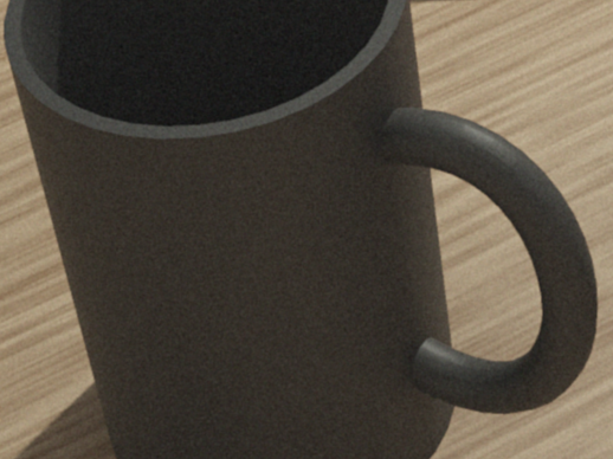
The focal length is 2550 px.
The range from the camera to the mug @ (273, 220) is 432 mm.
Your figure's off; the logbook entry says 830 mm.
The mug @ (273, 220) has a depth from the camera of 830 mm.
